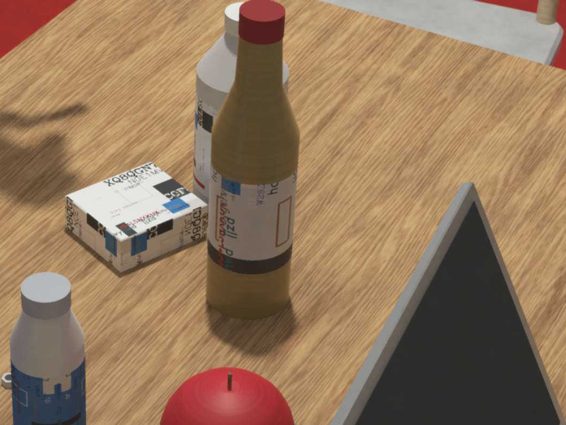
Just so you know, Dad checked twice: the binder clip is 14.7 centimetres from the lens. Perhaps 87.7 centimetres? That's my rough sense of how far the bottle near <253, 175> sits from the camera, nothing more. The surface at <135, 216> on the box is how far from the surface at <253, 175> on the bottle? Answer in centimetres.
14.8
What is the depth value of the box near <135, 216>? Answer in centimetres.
130.9
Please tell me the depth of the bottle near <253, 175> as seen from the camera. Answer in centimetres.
119.4
